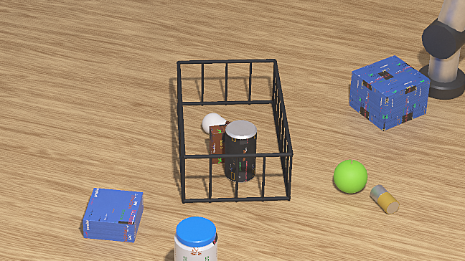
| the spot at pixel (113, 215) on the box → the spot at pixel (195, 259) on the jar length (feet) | 0.9 |
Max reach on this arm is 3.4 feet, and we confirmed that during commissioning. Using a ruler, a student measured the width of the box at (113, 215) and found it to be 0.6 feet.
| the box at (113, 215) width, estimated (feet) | 0.6 |
